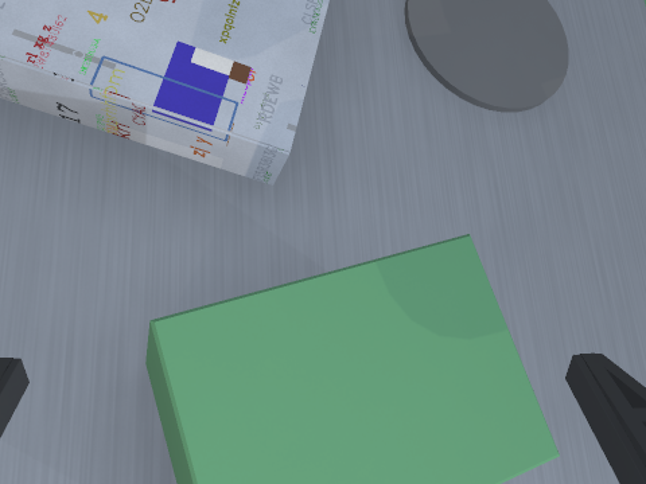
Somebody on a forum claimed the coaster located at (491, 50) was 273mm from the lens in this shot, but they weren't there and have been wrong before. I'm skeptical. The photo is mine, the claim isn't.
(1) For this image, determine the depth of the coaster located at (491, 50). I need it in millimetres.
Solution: 294
